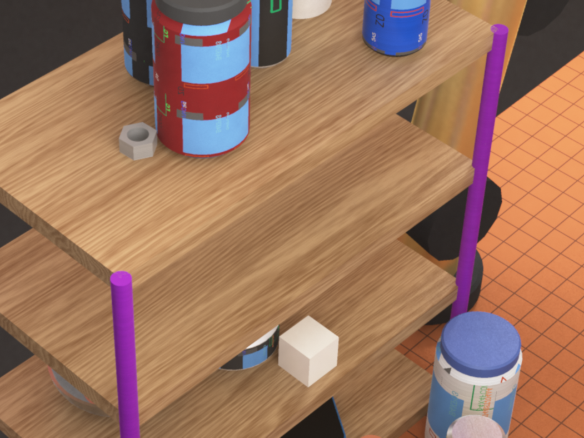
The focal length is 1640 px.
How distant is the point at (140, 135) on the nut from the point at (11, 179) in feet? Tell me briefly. About 0.3 ft, straight-line.
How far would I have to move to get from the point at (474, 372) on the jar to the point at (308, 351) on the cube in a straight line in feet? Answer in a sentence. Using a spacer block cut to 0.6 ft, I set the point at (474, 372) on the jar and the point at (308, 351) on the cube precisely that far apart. I get 0.6 ft.
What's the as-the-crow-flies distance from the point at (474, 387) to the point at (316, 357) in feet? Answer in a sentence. It comes to 0.6 ft.
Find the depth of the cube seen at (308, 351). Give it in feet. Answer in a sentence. That's 5.1 ft.
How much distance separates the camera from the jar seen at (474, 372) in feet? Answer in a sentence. The depth is 5.3 ft.
